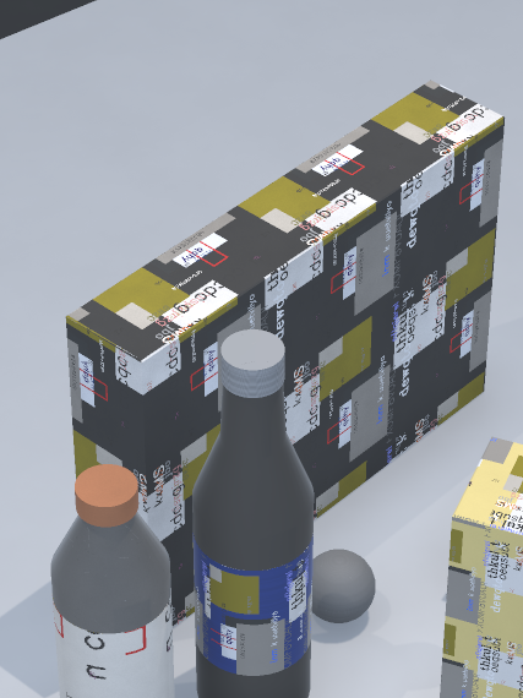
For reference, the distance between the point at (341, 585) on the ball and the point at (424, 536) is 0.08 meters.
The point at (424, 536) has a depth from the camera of 1.24 meters.
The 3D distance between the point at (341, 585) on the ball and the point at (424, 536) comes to 0.08 meters.
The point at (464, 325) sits 1.28 meters from the camera.
